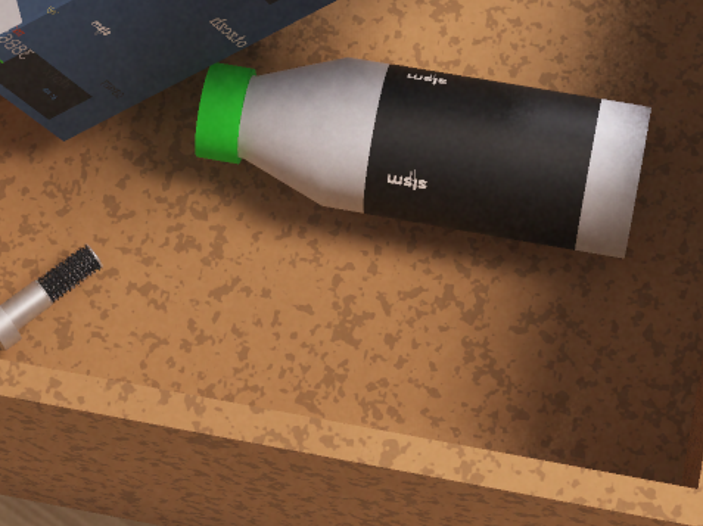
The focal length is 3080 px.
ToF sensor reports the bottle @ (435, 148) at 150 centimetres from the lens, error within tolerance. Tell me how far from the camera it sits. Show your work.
Depth: about 150.0 cm, as given
So the depth is 150.0 cm.
